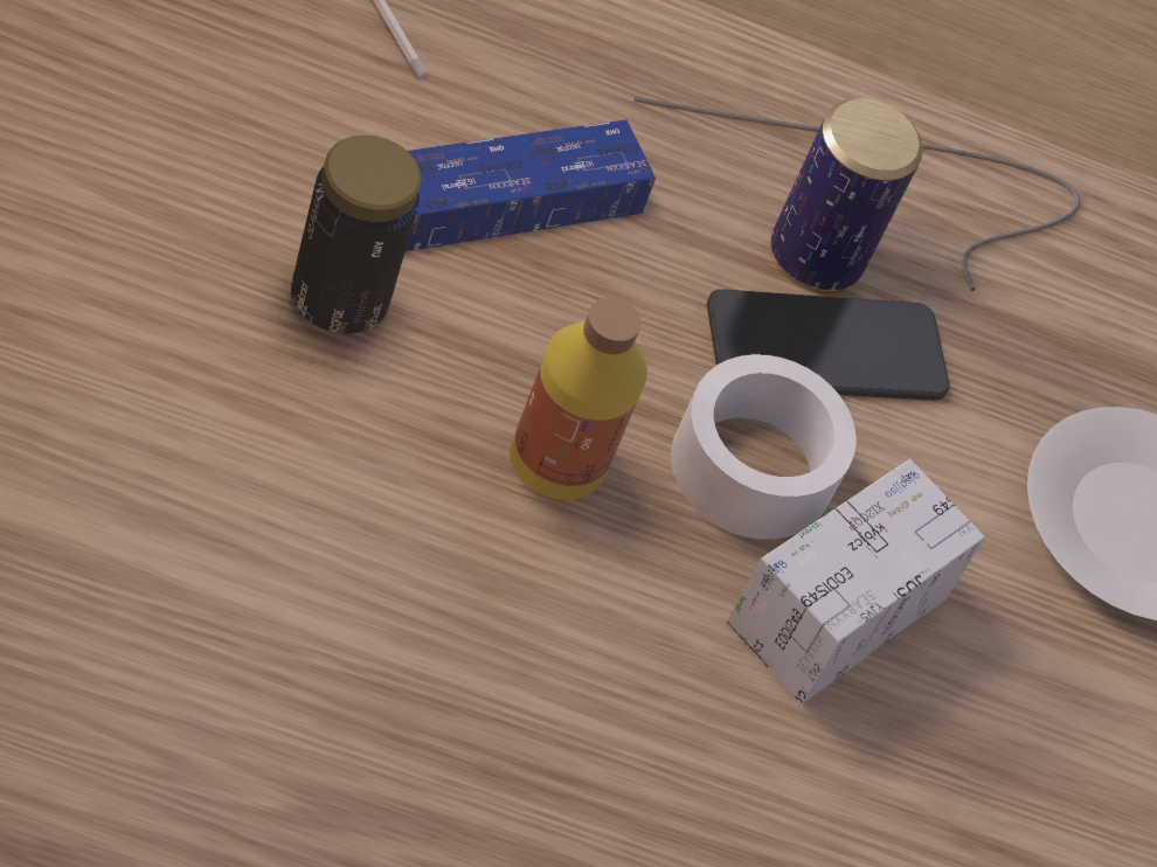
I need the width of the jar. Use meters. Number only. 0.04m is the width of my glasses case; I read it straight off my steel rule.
0.06

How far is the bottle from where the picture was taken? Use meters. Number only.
1.51

